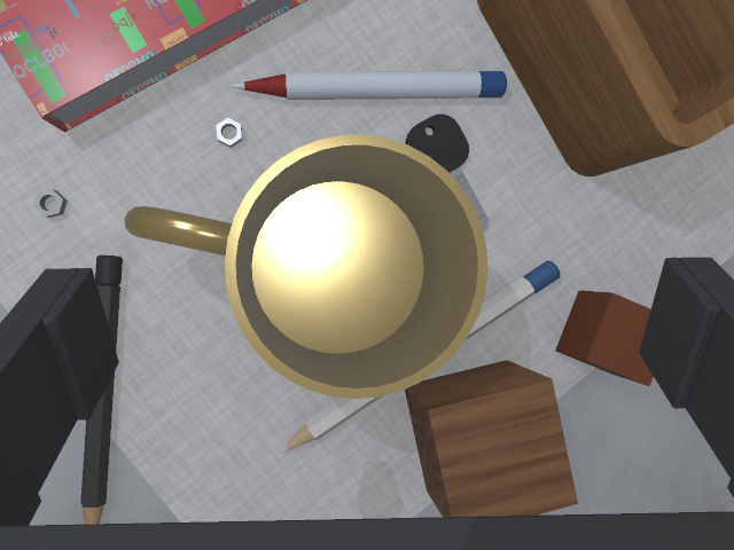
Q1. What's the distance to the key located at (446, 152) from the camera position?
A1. I'd estimate 10.1 in.

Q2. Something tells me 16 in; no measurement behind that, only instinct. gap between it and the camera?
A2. The depth is 10.1 in.

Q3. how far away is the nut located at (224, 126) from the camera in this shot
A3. 9.7 in or so.

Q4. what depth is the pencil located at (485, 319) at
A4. Approximately 10 in.

